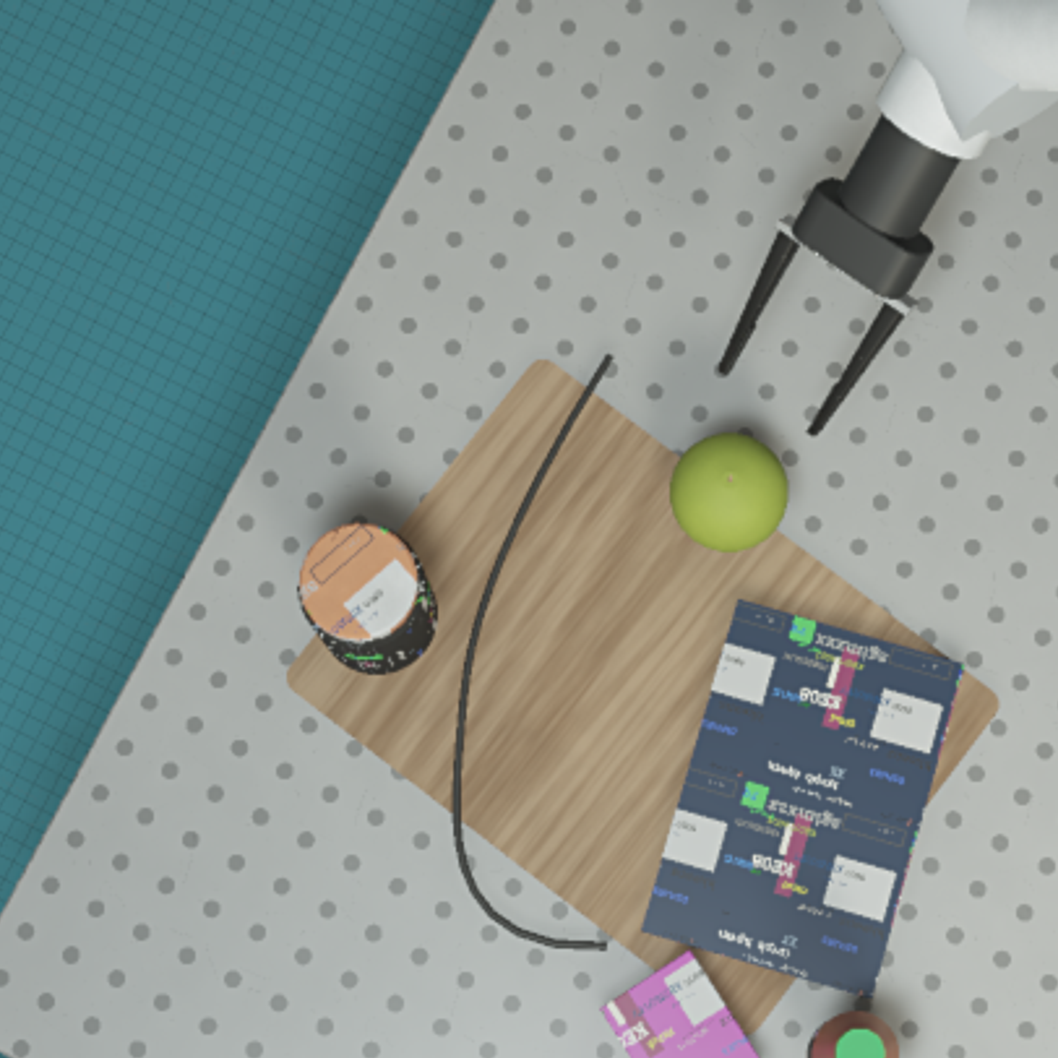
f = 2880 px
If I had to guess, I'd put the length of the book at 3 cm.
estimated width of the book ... 16 cm
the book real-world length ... 23 cm
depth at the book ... 192 cm
